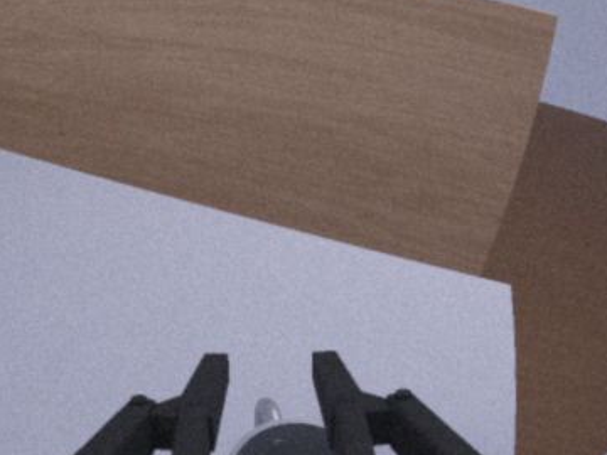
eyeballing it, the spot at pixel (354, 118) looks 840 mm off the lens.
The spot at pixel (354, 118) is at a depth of 630 mm.
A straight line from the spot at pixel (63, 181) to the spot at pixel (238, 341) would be 381 mm long.
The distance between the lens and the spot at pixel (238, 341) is 380 mm.
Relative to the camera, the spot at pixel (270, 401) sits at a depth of 230 mm.
